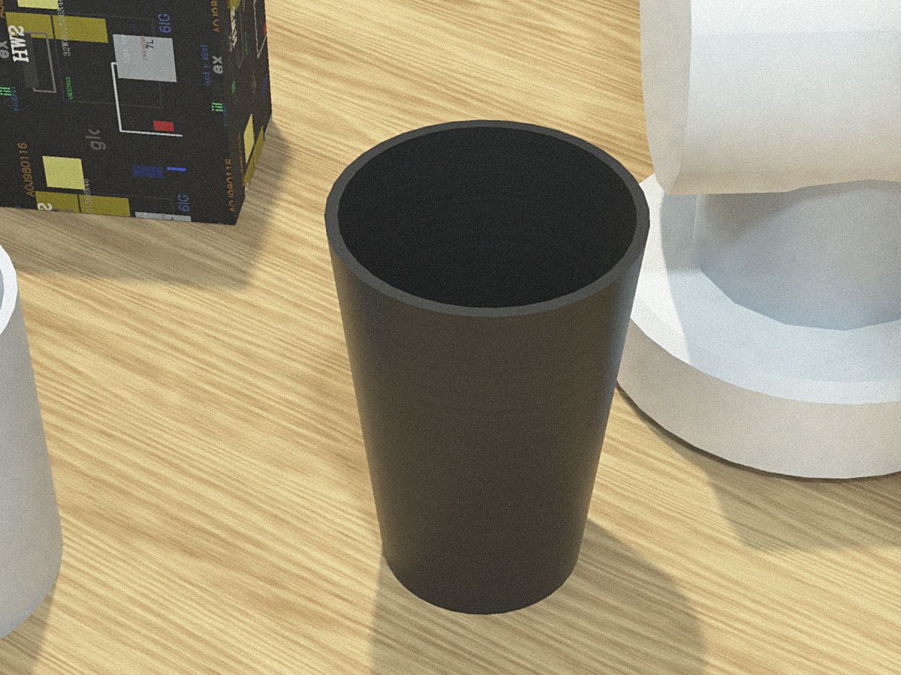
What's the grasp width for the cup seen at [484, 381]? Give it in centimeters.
6.5
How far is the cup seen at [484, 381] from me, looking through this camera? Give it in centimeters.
44
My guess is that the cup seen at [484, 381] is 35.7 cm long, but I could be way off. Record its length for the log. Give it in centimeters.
12.2
